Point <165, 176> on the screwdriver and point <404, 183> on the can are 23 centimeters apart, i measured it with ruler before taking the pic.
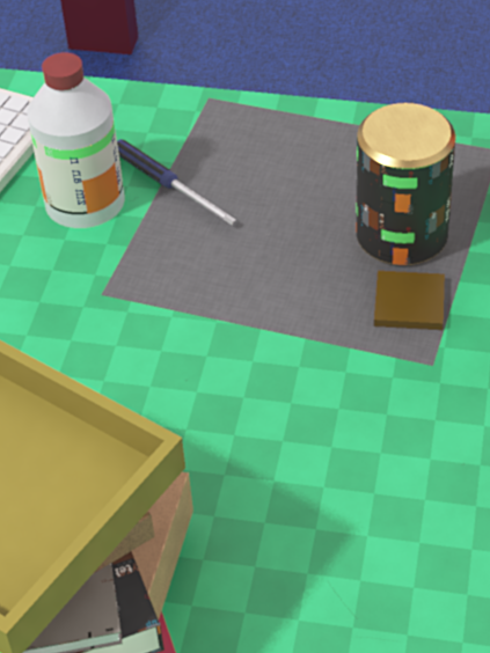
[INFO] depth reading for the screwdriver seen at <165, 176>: 121 centimeters.
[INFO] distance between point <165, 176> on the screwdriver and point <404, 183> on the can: 23 centimeters.
